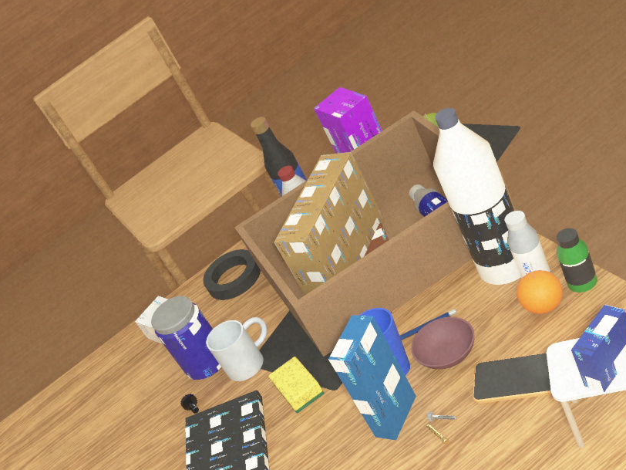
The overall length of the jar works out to 15 cm.
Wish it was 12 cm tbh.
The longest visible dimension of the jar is 15 cm.
